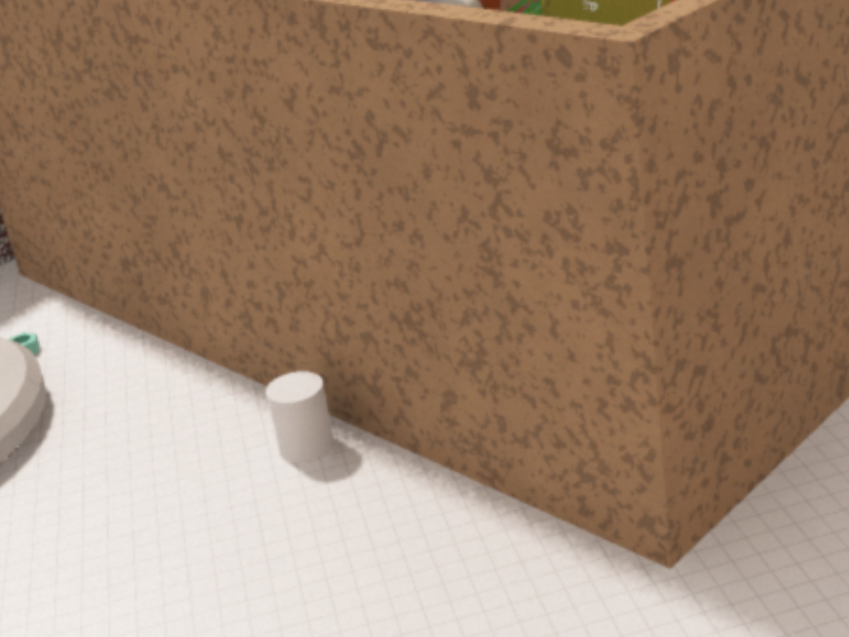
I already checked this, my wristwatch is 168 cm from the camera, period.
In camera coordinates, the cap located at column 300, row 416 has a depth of 47 cm.
